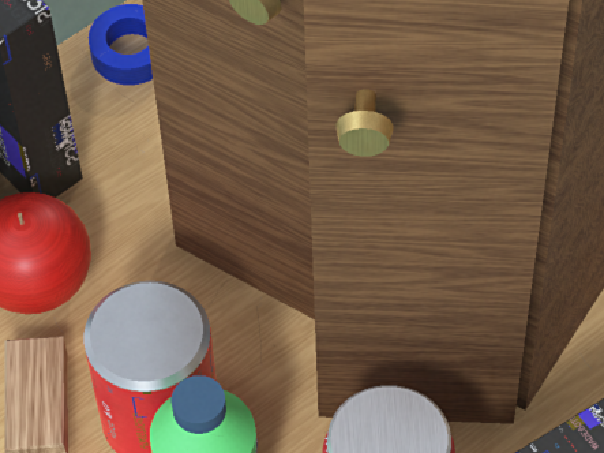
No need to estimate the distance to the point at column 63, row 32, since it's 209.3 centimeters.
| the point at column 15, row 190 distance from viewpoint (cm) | 145.7 |
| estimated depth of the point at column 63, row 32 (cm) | 209.3 |
